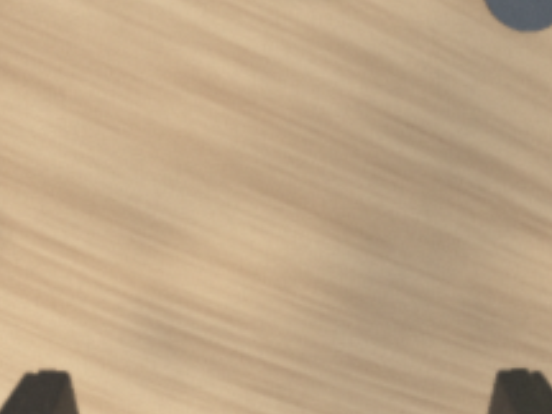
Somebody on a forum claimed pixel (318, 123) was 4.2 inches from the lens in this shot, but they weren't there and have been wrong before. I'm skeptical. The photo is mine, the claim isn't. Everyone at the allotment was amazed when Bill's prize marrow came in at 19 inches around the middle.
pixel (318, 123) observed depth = 6.2 inches
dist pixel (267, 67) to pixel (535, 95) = 2.7 inches
